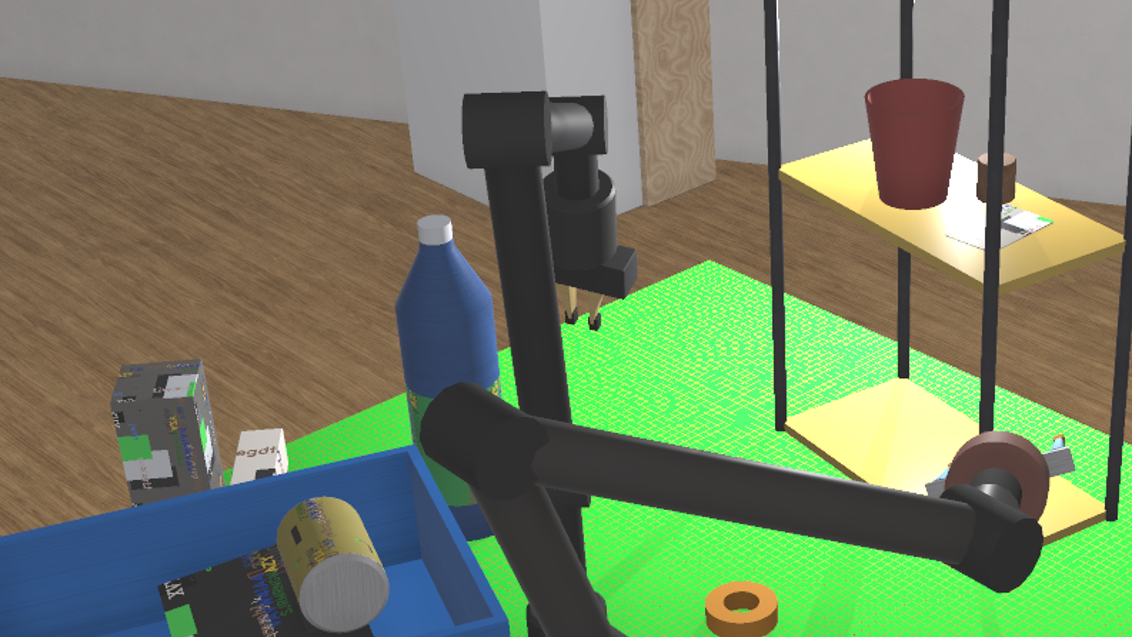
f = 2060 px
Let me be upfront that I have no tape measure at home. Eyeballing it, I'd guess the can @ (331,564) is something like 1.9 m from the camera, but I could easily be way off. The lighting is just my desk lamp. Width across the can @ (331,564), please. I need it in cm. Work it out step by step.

Distance ≈ 167.8 cm
Endpoints: (290, 581), (373, 548)
Apparent size = √((373 − 290)² + (581 − 548)²) = 89 px
Physical size = distance × apparent size / focal length = 167.8 × 89 / 2060 = 7.2 cm
